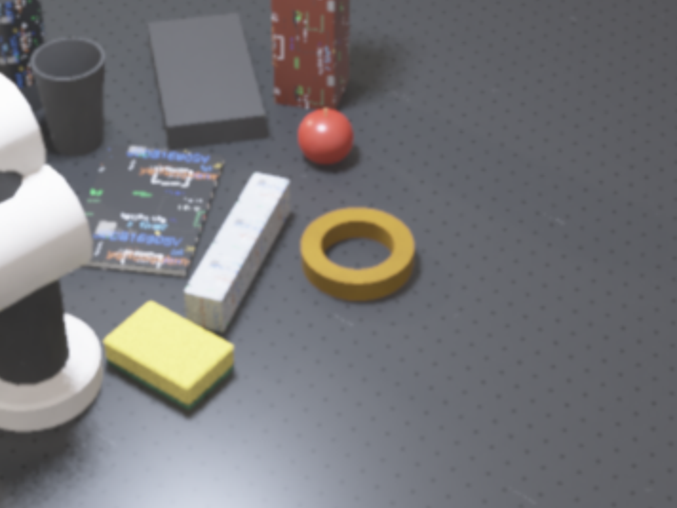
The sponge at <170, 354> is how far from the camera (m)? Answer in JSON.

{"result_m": 1.56}

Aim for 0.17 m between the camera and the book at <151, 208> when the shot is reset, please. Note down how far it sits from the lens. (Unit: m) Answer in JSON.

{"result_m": 1.75}

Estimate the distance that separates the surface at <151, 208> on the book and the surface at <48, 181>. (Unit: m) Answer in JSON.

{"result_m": 0.32}

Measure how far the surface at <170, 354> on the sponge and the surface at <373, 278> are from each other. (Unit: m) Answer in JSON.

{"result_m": 0.22}

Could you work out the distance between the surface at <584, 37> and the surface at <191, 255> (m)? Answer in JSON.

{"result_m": 0.61}

